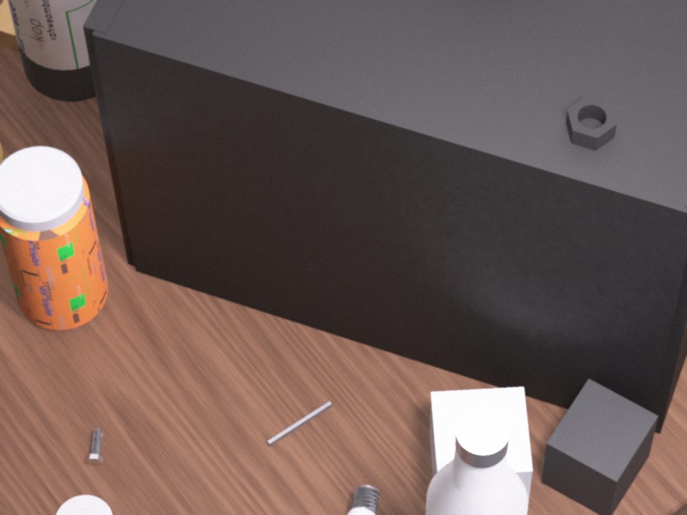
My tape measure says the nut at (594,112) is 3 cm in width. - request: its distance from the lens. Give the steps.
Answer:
Actual size ≈ 3.0 cm (as stated)
Edge pixels: (566, 116), (615, 130)
Size in pixels = √((615 - 566)² + (130 - 116)²) = 51 px
Focal length ≈ 2290 px
Depth = focal length · actual size / size in pixels = 2290 · 3.0 / 51 = 134.7 cm
